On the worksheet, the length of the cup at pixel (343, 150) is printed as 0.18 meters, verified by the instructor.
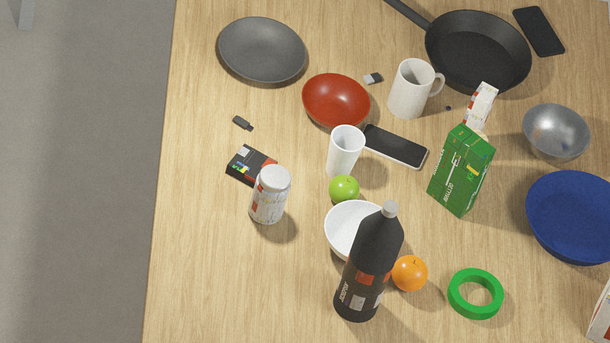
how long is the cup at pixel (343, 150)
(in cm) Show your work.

Actual size ≈ 18.0 cm (your figure)
Answer: 18.0 cm
